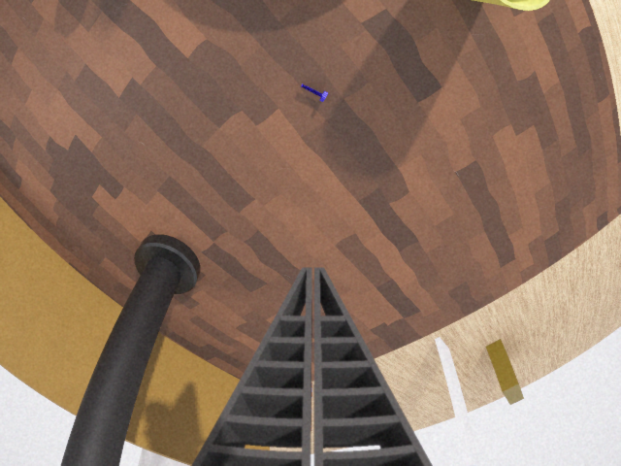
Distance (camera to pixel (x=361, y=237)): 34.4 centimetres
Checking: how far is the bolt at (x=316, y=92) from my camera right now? The camera is 24.4 centimetres from the bolt at (x=316, y=92).
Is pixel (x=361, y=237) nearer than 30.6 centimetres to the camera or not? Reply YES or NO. NO.
